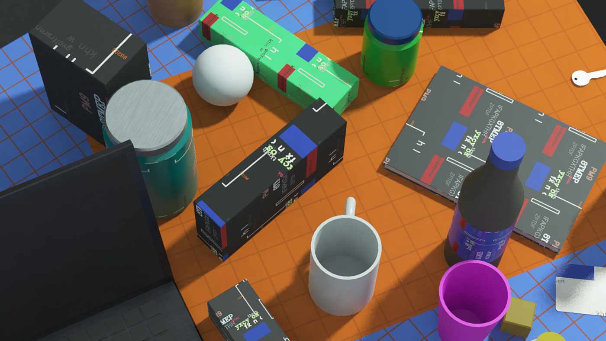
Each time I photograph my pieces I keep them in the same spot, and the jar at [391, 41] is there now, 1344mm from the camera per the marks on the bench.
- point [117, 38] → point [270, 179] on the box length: 206mm
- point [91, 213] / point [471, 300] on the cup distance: 388mm
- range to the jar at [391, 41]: 1344mm
